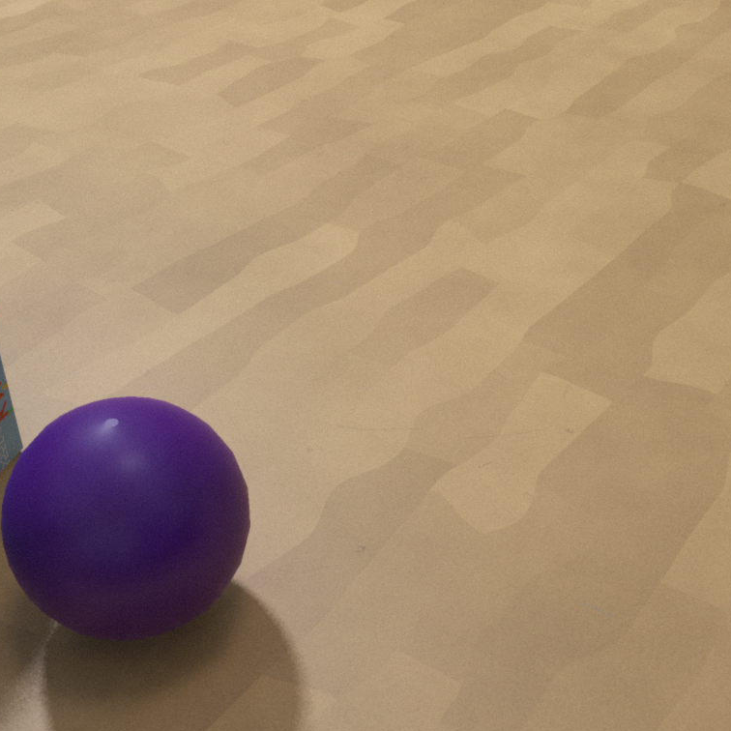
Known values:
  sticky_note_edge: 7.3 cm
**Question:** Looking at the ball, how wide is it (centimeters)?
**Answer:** 4.7 centimetres

